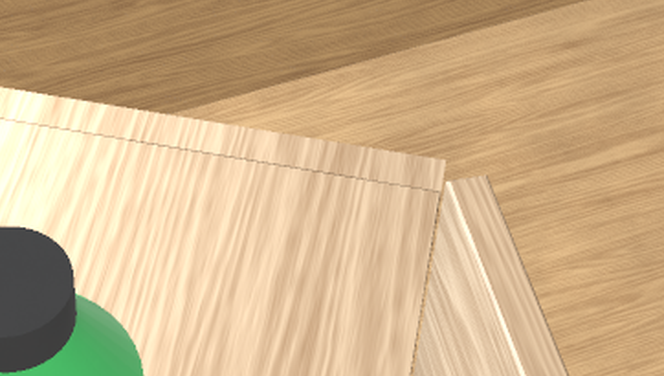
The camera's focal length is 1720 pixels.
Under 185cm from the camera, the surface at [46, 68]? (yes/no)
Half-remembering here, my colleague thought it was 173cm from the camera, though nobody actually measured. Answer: no
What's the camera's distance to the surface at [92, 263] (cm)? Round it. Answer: About 54cm.
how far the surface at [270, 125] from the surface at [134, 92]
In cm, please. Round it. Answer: I'd say 108cm.
